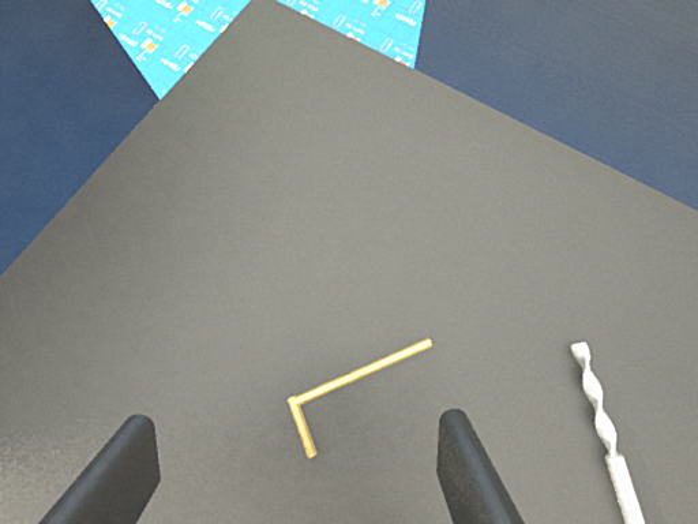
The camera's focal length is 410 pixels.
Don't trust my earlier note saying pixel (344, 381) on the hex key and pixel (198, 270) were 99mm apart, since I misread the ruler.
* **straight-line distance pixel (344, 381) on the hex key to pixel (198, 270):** 101mm.
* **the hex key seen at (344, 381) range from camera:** 204mm.
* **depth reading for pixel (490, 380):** 207mm.
